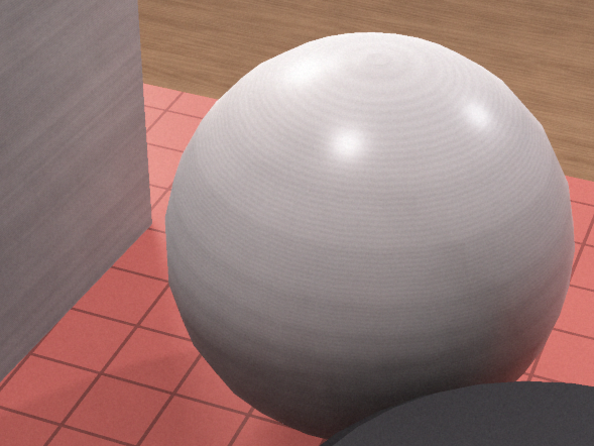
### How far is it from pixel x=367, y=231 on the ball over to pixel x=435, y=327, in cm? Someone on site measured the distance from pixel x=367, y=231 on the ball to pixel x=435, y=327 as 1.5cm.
1.5cm

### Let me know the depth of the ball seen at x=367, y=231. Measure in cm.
17.3cm

